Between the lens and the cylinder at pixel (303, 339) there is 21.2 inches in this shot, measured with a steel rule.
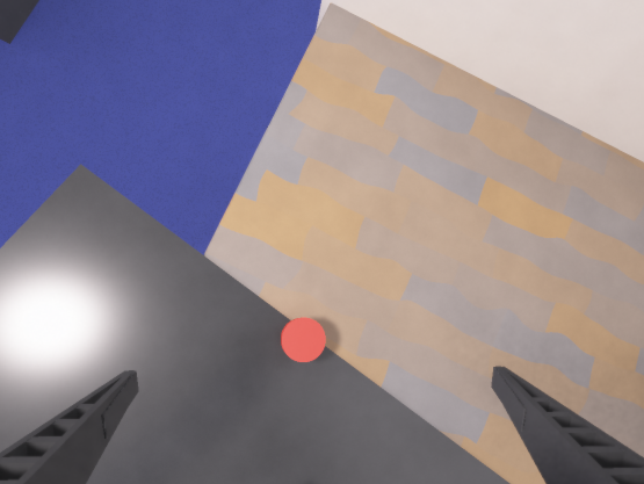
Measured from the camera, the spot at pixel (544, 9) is 20.7 inches away.
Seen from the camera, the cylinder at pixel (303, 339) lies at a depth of 21.2 inches.
